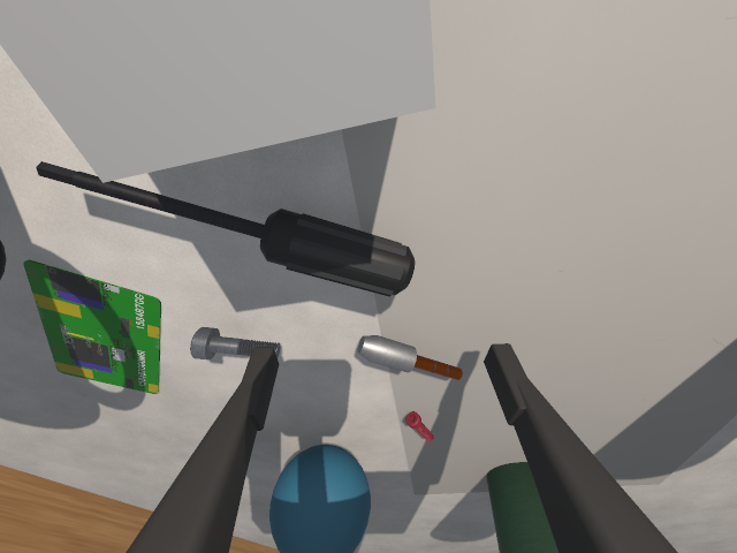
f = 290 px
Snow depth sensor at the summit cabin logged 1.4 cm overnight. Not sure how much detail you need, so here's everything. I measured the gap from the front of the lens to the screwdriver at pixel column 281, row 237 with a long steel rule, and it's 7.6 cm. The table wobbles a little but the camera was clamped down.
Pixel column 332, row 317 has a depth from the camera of 11.5 cm.
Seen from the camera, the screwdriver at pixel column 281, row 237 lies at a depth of 7.6 cm.
